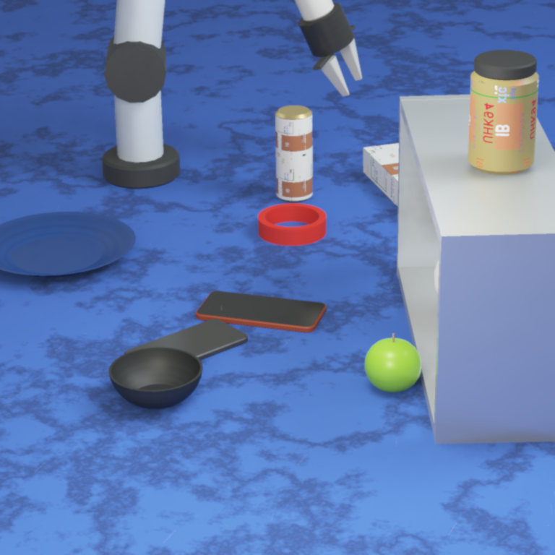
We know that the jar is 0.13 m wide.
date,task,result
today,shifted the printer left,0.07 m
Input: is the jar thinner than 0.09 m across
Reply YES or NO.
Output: NO
